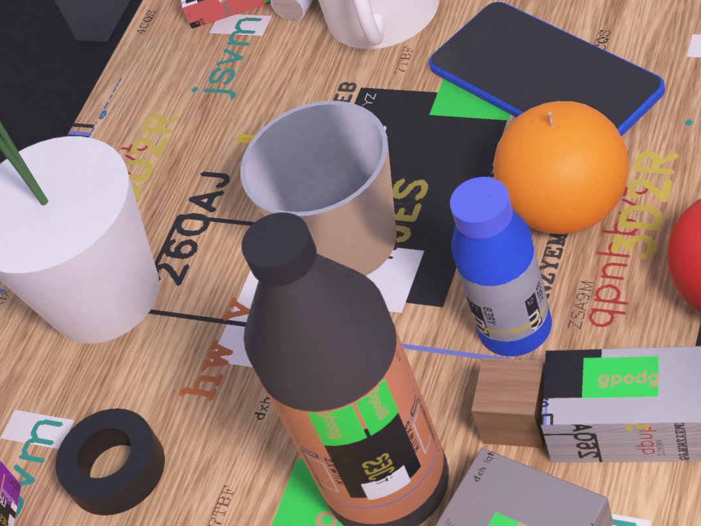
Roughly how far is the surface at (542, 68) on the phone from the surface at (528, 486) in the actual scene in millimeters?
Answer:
313 millimeters
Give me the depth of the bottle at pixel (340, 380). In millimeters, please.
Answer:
640 millimeters
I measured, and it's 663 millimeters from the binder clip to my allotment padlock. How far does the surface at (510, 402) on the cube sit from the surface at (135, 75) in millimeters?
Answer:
424 millimeters
